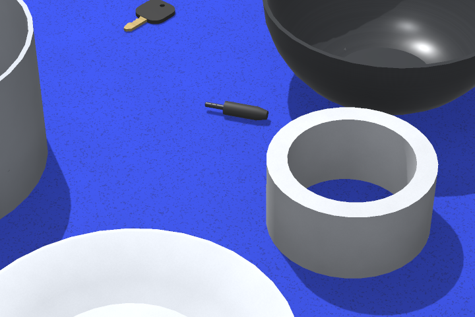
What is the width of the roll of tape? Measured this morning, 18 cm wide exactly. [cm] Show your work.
Real size = 18.0 cm (your figure)
No estimate is needed, so the answer is 18.0 cm.
